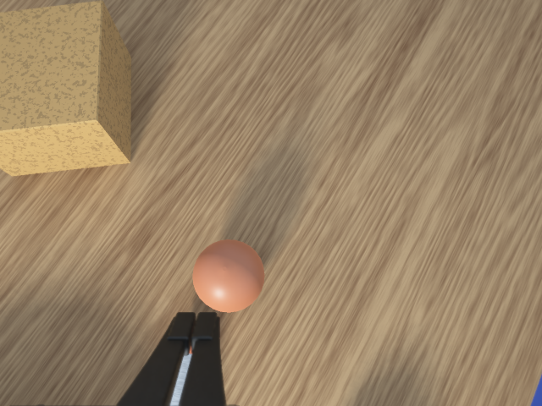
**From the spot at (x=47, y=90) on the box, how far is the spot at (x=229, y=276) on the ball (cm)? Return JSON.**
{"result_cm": 14.9}

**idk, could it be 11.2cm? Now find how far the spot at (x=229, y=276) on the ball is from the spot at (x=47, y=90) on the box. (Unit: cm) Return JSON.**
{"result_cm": 14.9}

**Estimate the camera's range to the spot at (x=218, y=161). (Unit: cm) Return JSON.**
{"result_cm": 26.6}

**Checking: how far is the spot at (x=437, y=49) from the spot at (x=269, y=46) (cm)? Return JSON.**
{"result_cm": 12.1}

